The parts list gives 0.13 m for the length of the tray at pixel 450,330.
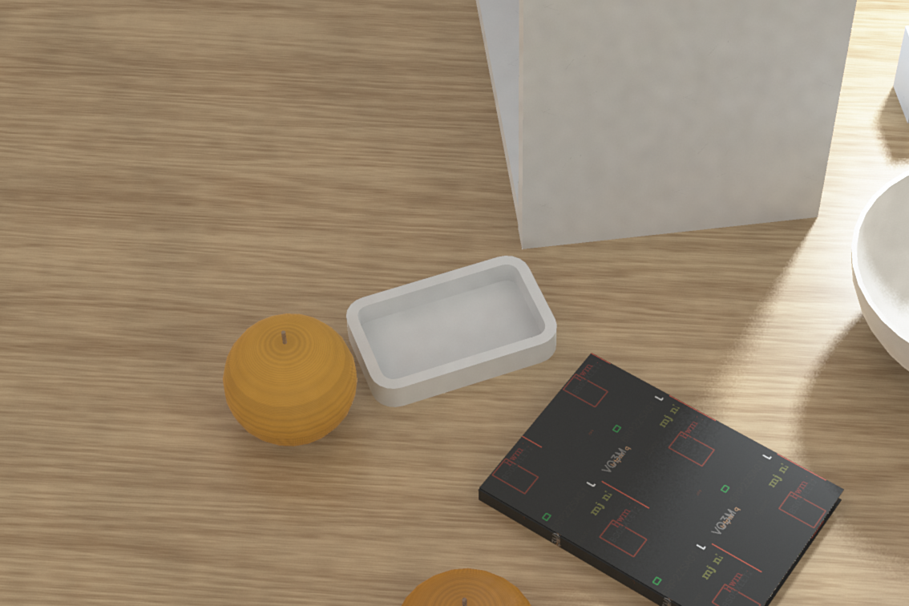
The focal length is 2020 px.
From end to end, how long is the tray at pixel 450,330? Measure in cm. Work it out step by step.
Real size ≈ 13.0 cm (as stated)
There's nothing to calculate: the length is 13.0 cm.
